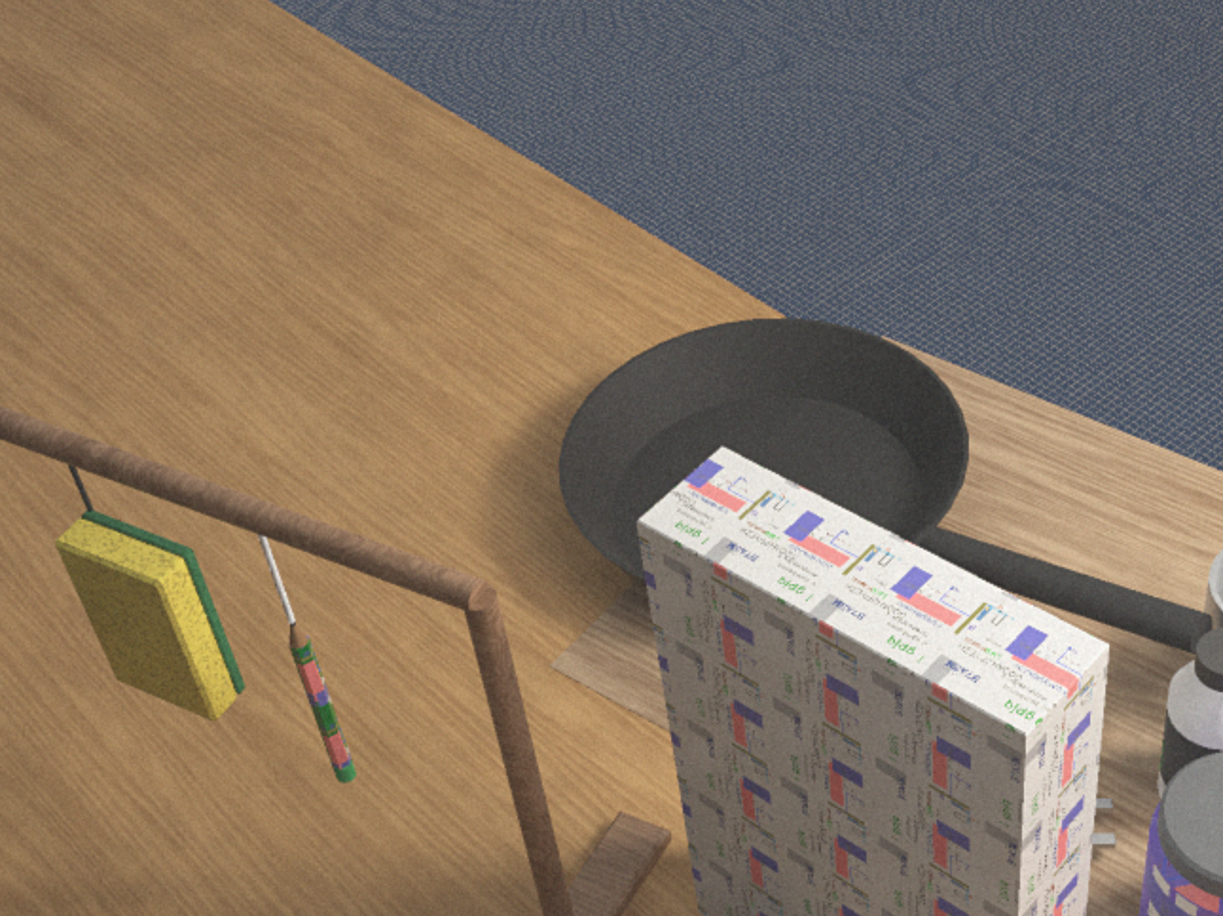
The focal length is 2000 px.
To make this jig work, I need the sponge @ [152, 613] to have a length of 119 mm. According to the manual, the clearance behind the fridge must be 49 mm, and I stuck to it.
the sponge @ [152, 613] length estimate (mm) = 106
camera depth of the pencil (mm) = 941
